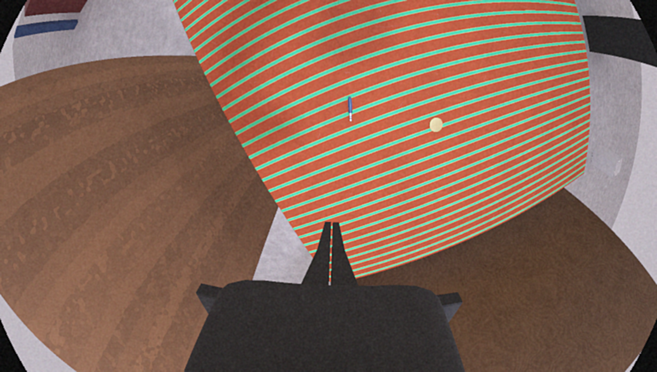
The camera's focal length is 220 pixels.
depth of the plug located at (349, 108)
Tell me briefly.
Somewhere near 332 mm.

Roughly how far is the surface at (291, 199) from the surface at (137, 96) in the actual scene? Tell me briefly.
~557 mm

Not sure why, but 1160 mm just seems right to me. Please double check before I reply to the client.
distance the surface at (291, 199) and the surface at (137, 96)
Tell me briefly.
approx 557 mm

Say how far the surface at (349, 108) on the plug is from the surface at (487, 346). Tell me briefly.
About 583 mm.

